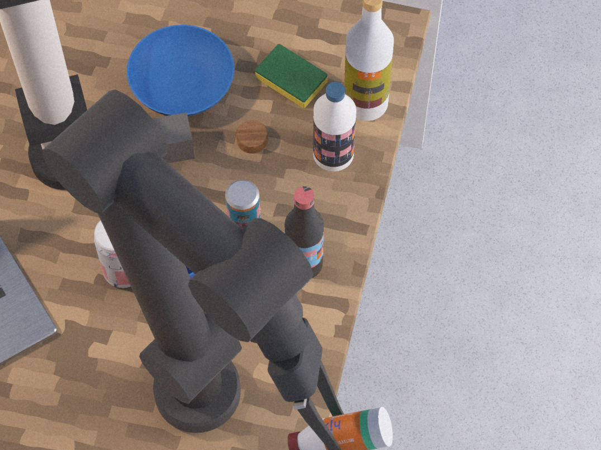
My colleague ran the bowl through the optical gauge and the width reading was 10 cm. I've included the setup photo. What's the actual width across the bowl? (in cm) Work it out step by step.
True size = 10.0 cm (from the question)
So the width is 10.0 cm.
